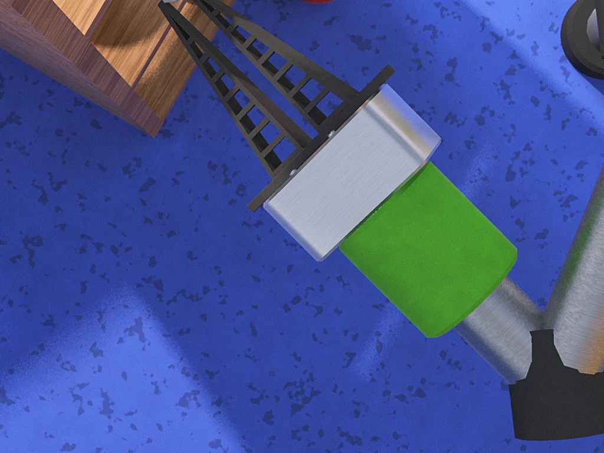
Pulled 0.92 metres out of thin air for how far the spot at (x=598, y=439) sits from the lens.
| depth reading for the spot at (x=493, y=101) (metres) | 1.152 |
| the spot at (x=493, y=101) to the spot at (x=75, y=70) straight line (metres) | 0.461 |
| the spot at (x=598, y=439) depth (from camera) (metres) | 1.142 |
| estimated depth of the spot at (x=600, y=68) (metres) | 1.119 |
